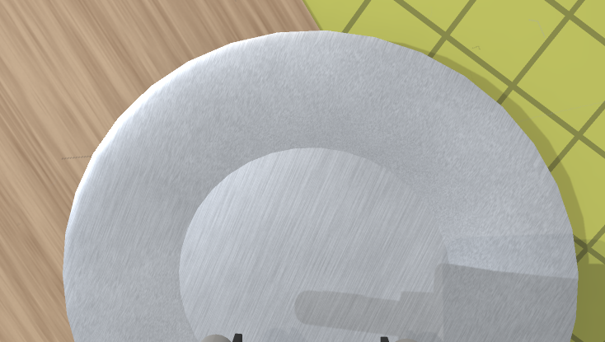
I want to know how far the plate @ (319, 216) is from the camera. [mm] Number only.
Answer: 164
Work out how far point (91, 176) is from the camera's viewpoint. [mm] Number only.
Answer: 157
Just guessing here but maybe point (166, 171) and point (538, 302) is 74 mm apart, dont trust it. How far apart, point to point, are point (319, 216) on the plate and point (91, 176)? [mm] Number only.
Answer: 78
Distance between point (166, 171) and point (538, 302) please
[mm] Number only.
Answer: 131
